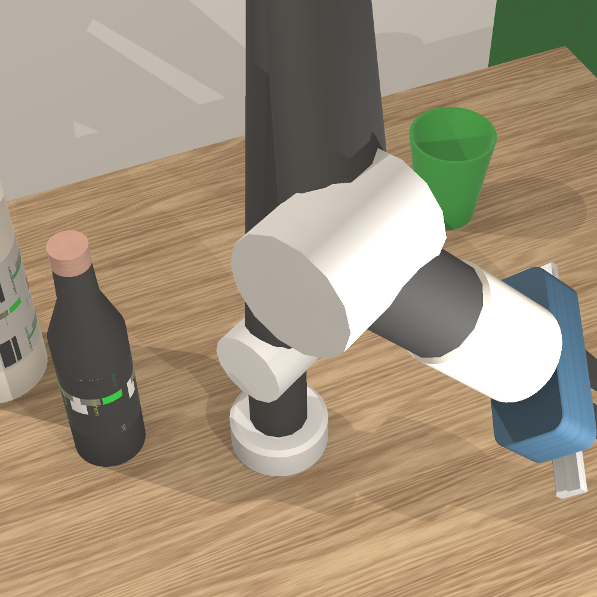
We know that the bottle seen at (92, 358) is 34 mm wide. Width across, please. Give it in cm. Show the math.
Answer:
Real span = 3.4 cm (given)
No estimate is needed, so the answer is 3.4 cm.
